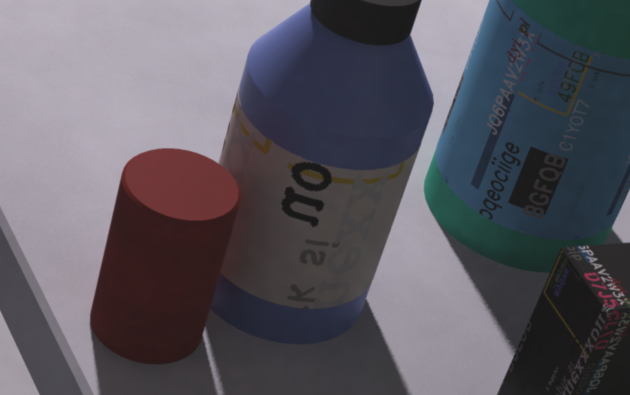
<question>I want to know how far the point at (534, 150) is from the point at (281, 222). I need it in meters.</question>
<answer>Approximately 0.103 m</answer>
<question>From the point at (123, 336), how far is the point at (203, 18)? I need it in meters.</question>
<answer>Approximately 0.198 m</answer>
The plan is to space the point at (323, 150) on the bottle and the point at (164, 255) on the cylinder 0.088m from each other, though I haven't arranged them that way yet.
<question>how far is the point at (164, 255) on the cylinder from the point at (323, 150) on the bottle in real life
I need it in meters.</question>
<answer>Approximately 0.053 m</answer>
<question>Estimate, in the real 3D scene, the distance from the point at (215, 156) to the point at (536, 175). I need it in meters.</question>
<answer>Approximately 0.112 m</answer>
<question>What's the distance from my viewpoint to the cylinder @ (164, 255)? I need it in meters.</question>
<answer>Approximately 0.464 m</answer>
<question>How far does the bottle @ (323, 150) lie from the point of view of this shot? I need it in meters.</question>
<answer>Approximately 0.468 m</answer>
